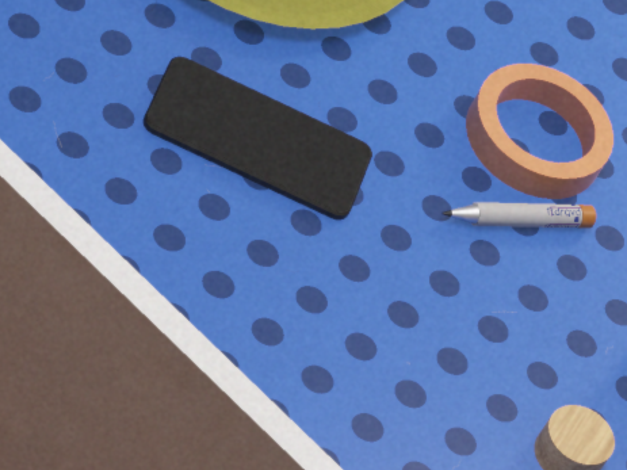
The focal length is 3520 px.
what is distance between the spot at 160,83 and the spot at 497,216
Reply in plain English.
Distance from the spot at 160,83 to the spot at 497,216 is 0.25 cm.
Roughly 0.25 m. The 0.25 cm figure must have the wrong number or unit.
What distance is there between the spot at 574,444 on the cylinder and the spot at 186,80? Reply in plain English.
I'd say 0.37 m.
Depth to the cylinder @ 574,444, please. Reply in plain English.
I'd say 2.32 m.
